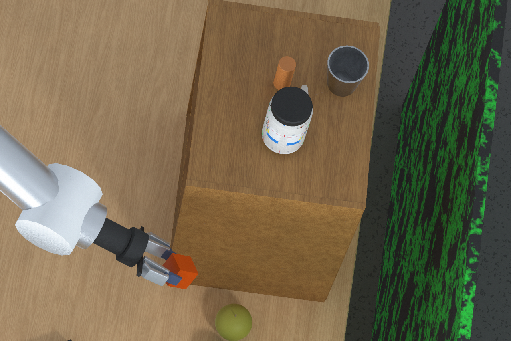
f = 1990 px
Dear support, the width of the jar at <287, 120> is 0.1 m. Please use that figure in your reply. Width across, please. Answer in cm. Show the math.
Actual size = 10.0 cm (as stated)
No estimate is needed, so the answer is 10.0 cm.
